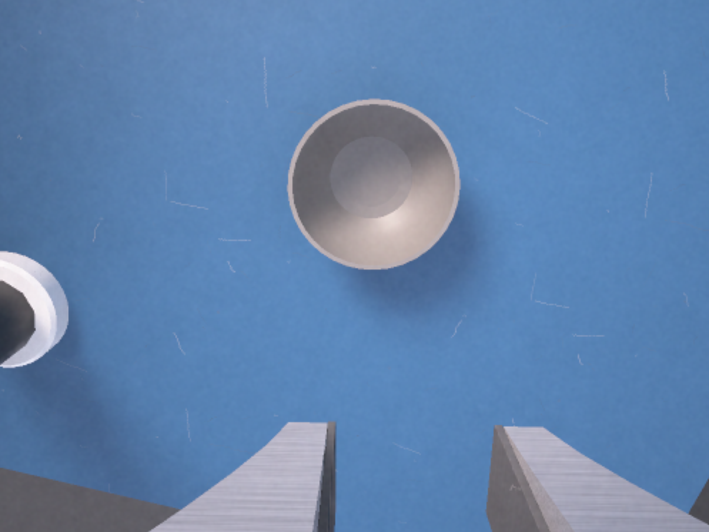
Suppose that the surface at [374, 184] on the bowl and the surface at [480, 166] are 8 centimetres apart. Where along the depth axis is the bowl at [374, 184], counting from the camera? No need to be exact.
37 centimetres

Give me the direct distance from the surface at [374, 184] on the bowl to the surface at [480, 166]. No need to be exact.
8 centimetres

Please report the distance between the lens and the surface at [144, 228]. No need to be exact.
39 centimetres

